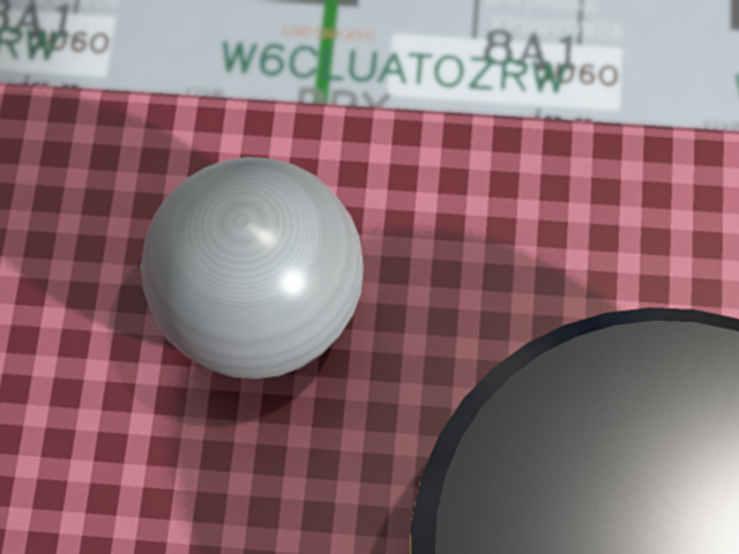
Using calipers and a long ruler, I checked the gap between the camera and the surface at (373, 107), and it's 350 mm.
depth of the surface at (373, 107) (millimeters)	350
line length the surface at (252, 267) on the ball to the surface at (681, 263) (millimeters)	89
